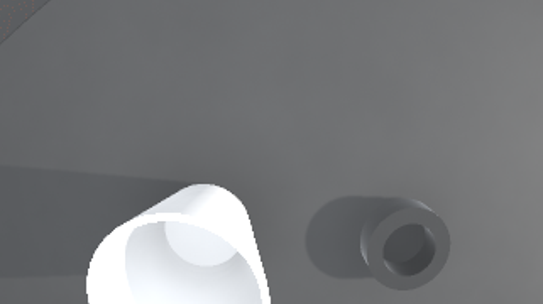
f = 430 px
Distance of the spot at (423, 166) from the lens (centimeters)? Around 24.1 centimeters
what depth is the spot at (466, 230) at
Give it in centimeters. Around 24.8 centimeters
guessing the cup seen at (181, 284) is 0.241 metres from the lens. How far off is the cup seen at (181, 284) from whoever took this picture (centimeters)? Around 22.3 centimeters
